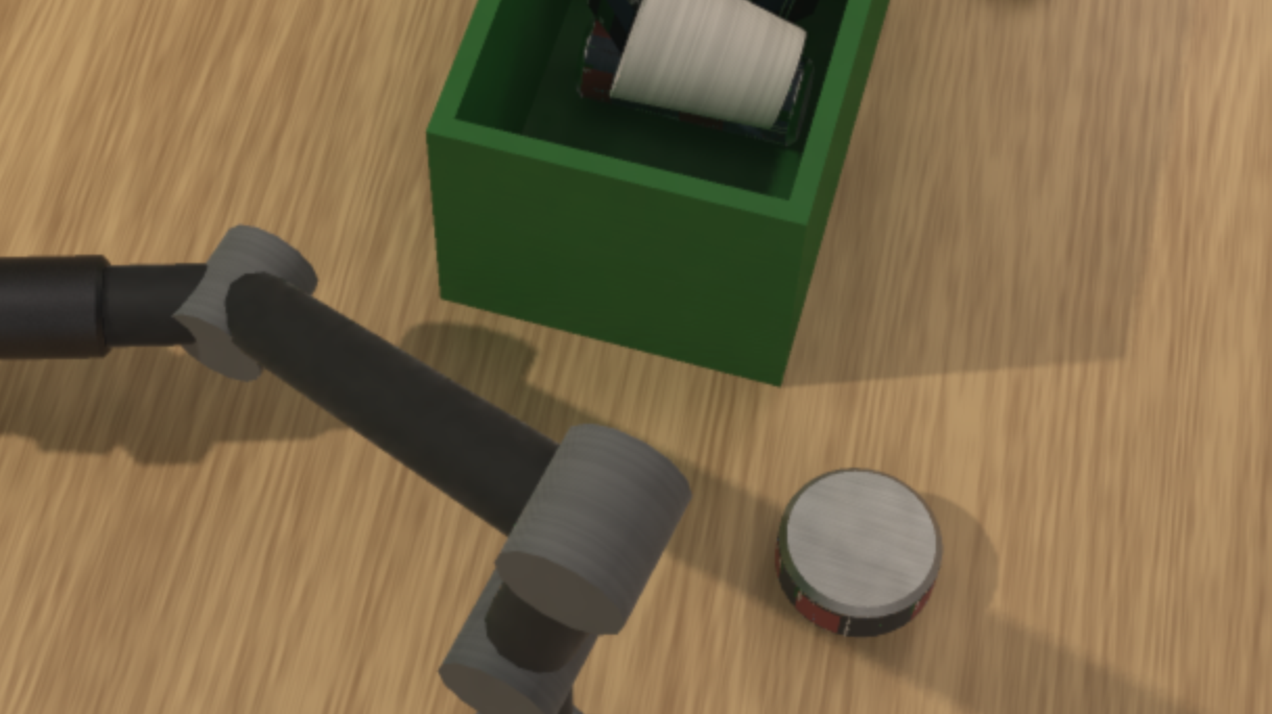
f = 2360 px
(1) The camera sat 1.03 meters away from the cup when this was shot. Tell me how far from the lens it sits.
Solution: 1.03 meters
